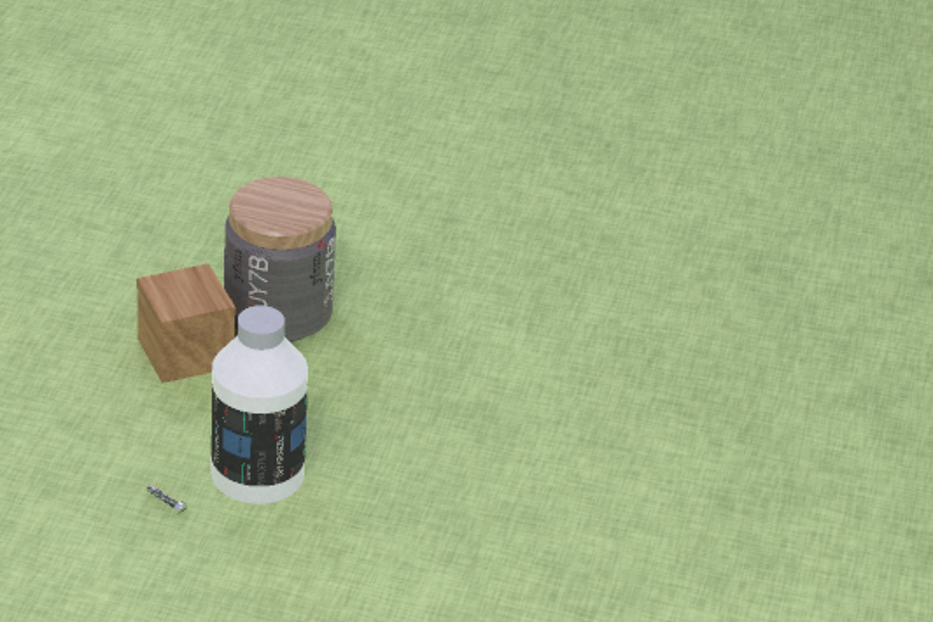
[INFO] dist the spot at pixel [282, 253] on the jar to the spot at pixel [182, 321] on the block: 0.08 meters
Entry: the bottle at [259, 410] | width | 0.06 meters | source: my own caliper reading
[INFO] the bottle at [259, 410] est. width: 0.06 meters
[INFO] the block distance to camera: 2.01 meters
